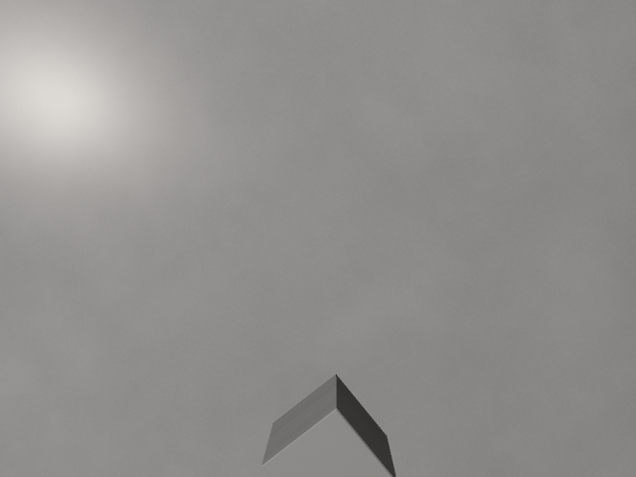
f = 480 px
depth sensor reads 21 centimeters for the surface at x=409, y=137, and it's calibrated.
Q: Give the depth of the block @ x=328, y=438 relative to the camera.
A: 18.3 centimeters.
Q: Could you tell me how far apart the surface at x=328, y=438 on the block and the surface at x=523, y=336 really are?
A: 9.9 centimeters.
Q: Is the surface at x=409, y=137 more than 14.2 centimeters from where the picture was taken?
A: Yes.
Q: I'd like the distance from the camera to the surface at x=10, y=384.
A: 22.4 centimeters.
